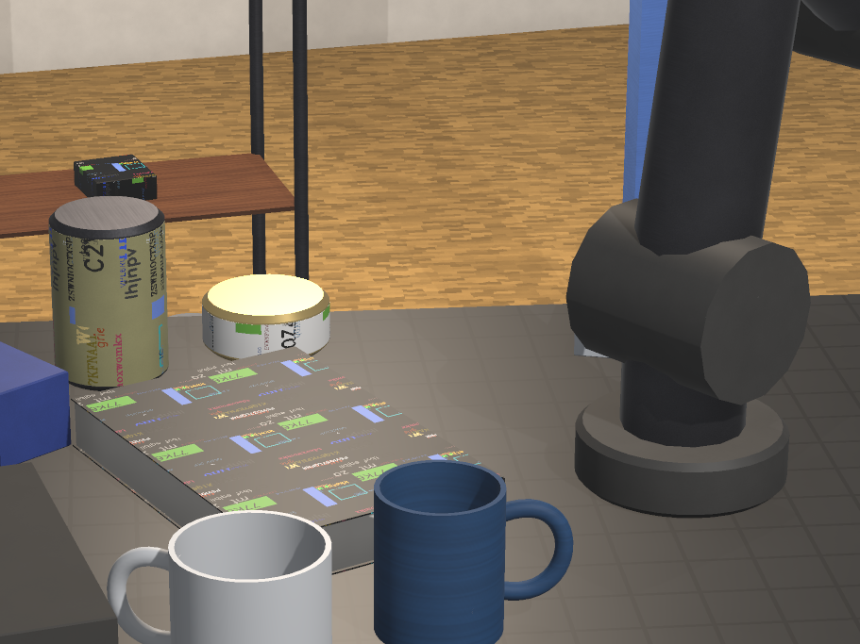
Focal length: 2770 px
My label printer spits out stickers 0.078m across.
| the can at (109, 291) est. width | 0.07m. |
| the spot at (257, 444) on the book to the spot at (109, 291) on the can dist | 0.18m. |
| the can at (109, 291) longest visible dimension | 0.12m. |
